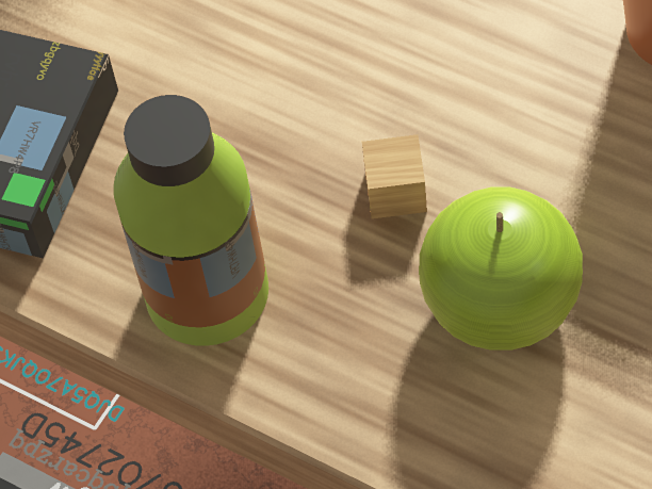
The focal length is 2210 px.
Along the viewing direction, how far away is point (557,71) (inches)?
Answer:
around 35.8 inches
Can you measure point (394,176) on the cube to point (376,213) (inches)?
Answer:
around 0.8 inches
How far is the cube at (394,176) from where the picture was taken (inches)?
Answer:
around 34 inches
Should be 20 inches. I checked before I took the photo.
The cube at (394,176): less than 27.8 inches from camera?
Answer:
yes
